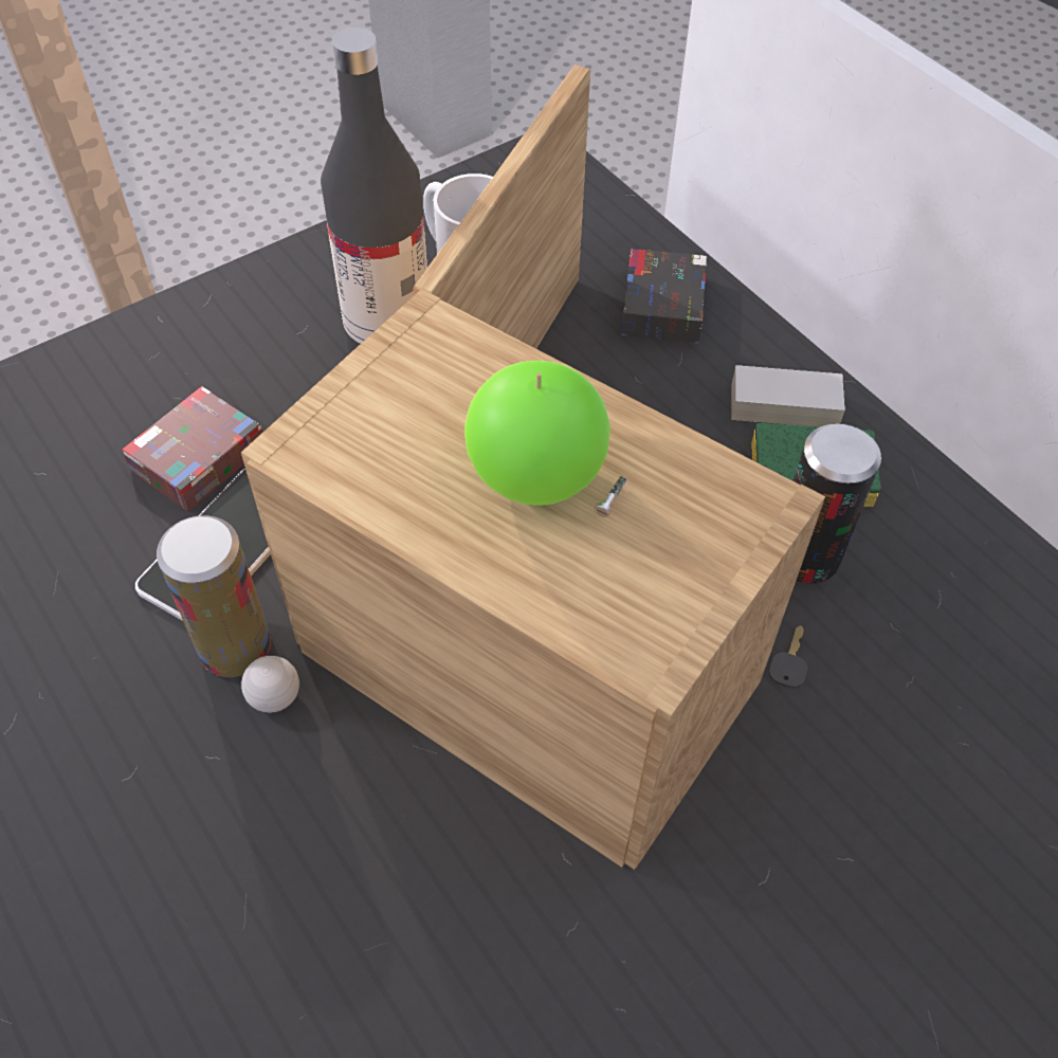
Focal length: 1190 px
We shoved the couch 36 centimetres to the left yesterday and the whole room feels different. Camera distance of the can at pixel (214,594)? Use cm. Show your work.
Real size: about 5.2 cm
Edges: (179, 612), (252, 580)
Apparent size = sqrt((252 - 179)^2 + (612 - 580)^2) = 80 px
Distance from the camera = focal length * real size / apparent size = 1190 * 5.2 / 80 = 77.3 cm
